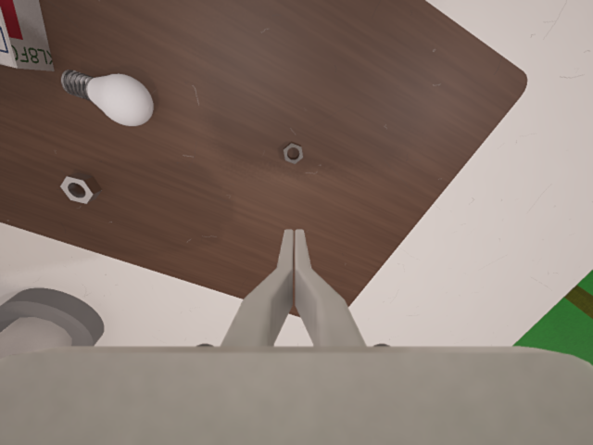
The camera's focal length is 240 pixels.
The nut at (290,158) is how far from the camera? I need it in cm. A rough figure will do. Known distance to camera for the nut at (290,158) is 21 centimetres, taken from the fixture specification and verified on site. Using the given value, 21 centimetres.
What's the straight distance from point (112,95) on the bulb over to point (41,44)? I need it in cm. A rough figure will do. Straight line: 7 centimetres.
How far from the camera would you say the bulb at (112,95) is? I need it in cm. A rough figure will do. The camera is 16 centimetres from the bulb at (112,95).
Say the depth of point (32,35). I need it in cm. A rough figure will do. The depth is 16 centimetres.
